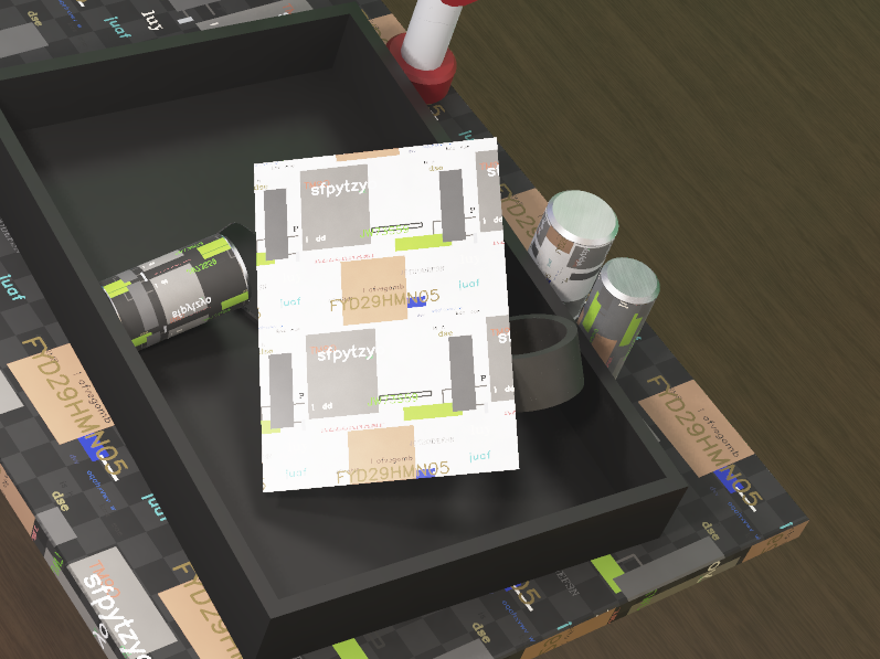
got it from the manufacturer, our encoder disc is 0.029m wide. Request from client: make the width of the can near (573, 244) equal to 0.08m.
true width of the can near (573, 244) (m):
0.06
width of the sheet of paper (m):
0.21
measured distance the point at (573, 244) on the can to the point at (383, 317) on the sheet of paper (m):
0.2
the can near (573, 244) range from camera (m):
2.16
